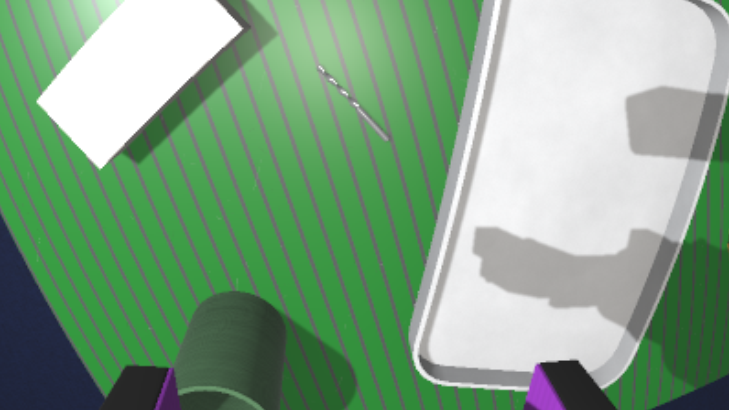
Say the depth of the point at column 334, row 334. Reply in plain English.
It's 36.3cm away.
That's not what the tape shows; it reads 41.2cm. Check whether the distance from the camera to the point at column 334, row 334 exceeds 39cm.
yes
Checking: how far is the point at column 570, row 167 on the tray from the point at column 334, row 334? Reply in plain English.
It comes to 22.1cm.
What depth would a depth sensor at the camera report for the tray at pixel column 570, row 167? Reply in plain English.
The depth is 37.4cm.
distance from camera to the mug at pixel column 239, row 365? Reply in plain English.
31.2cm from the camera.
